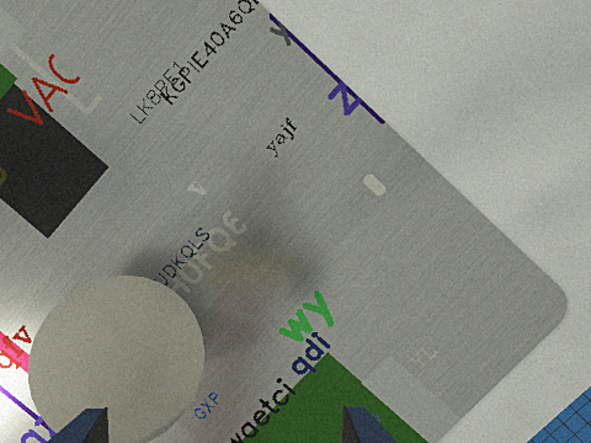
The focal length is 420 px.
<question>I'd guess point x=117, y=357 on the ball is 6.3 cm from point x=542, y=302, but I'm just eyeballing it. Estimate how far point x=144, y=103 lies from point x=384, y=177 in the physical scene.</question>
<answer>11.5 cm</answer>
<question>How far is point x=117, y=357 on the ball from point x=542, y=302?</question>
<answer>19.2 cm</answer>
